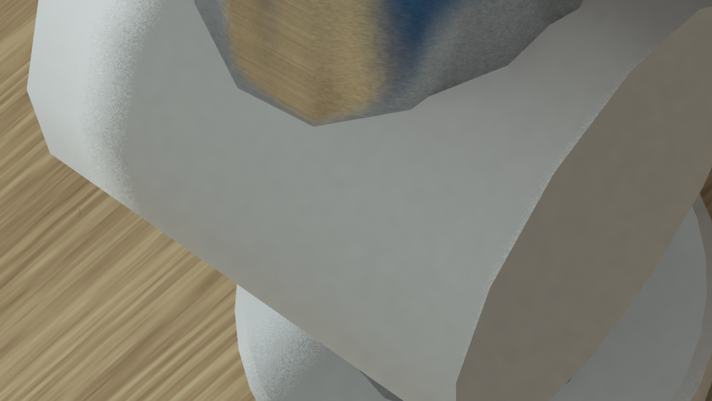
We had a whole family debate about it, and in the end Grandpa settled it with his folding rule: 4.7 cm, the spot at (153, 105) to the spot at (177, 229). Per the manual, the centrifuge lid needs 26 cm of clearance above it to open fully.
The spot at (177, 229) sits 51.1 cm from the camera.
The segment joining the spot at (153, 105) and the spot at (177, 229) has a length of 4.7 cm.
